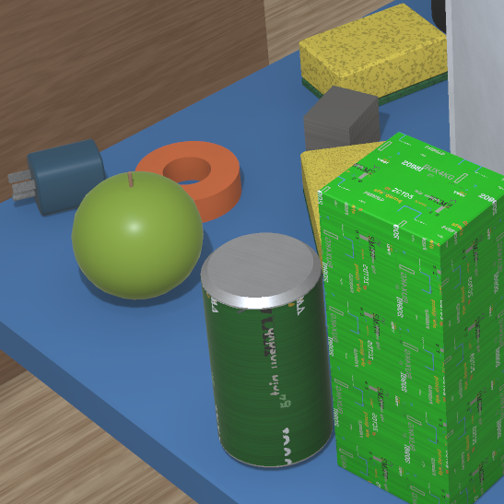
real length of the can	13.3 cm.
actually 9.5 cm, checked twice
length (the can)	9.5 cm.
